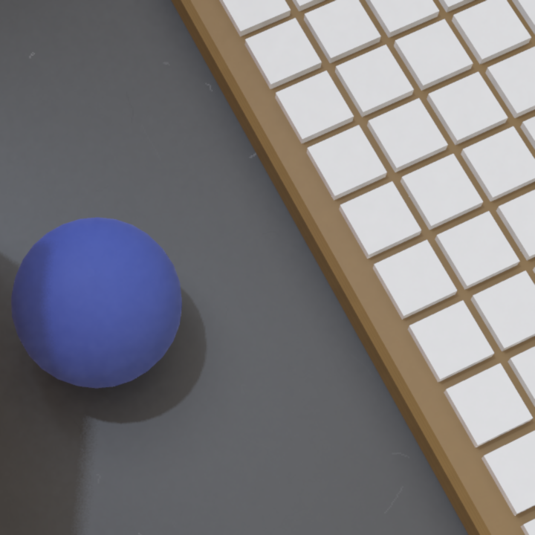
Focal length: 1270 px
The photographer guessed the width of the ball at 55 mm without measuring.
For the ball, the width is 43 mm.
